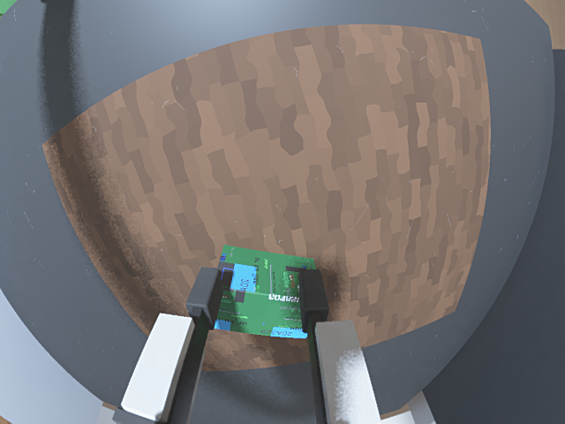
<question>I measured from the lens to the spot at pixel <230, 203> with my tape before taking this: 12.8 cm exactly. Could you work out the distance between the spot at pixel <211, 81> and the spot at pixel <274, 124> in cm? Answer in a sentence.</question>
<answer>From the spot at pixel <211, 81> to the spot at pixel <274, 124> it is 4 cm.</answer>
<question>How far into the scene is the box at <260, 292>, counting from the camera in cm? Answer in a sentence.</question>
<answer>The depth of the box at <260, 292> is 10.8 cm.</answer>
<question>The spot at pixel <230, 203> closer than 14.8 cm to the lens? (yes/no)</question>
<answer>Yes.</answer>
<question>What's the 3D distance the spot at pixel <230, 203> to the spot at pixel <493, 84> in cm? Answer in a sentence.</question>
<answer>Taking depth into account, the spot at pixel <230, 203> and the spot at pixel <493, 84> are 21.1 cm apart.</answer>
